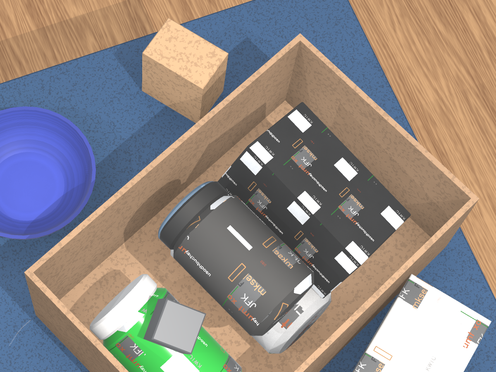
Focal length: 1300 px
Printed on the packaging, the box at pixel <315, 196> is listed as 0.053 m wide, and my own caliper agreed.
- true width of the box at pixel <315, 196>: 0.053 m.
